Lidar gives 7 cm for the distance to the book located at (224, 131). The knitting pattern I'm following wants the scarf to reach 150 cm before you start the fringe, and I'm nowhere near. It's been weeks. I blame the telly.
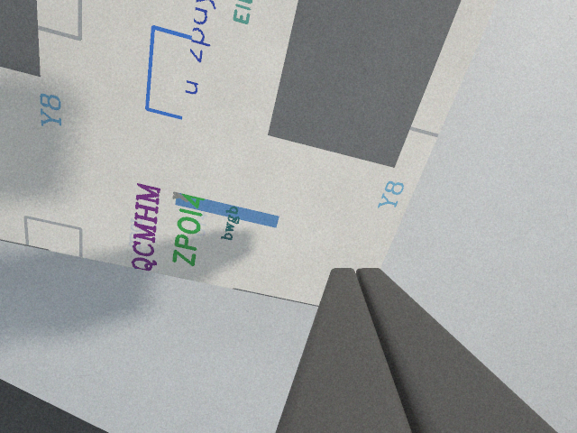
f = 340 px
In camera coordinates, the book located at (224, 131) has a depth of 7 cm.
